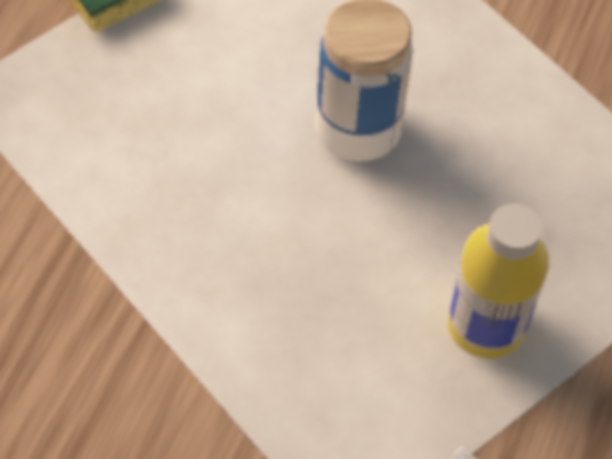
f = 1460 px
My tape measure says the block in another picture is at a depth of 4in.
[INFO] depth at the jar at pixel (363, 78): 37in.
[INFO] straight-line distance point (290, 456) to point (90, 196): 9in.
